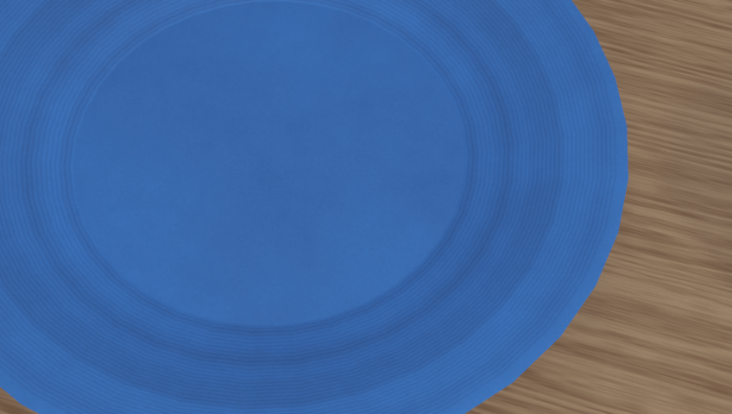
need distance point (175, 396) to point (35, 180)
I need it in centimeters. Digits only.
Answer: 7.9
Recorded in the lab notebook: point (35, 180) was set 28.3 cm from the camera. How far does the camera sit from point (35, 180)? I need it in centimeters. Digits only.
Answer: 28.3
